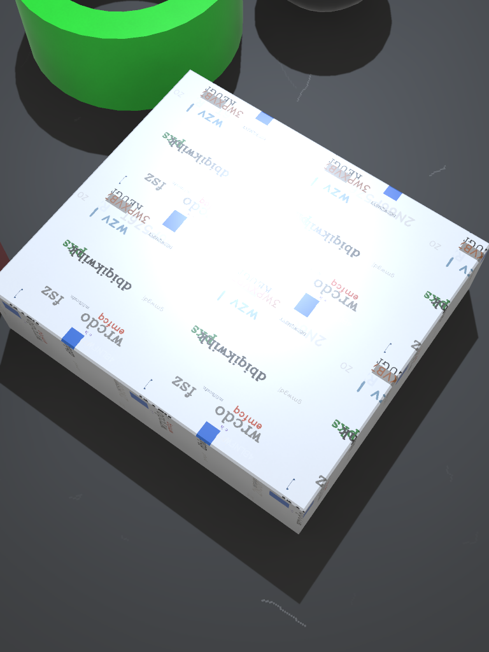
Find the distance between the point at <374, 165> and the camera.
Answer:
About 40.5 centimetres.
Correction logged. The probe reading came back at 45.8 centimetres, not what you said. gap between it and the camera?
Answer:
45.8 centimetres.
